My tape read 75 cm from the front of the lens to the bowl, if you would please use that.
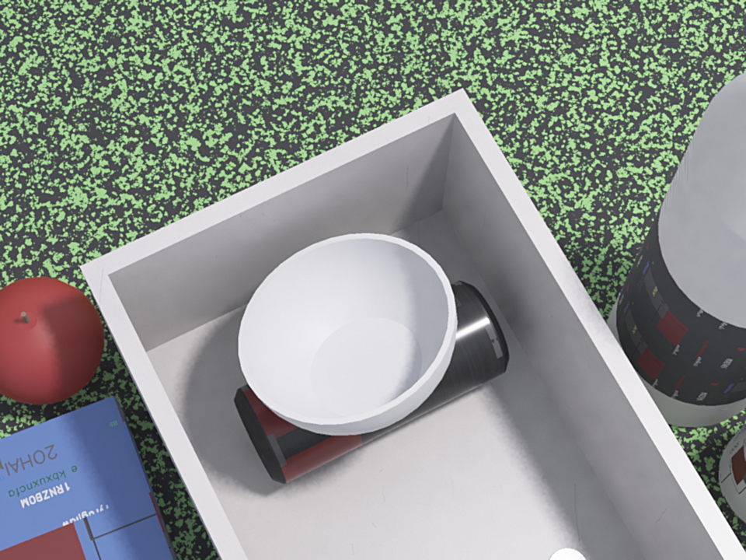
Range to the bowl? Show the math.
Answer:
Depth ≈ 75.0 cm (as stated)
No estimate is needed, so the answer is 75.0 cm.
